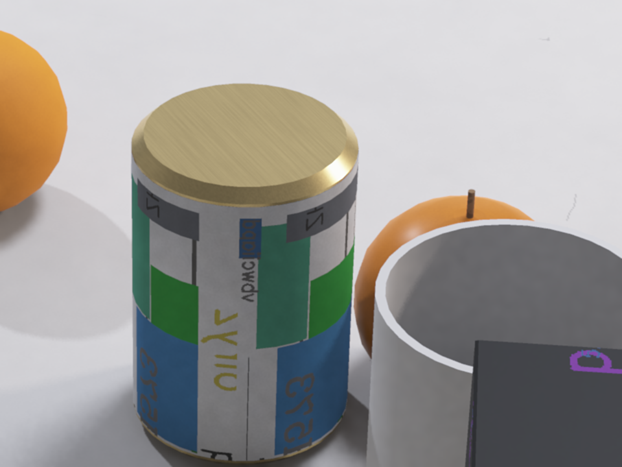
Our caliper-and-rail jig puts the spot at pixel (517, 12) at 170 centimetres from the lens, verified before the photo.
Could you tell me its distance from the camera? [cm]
170
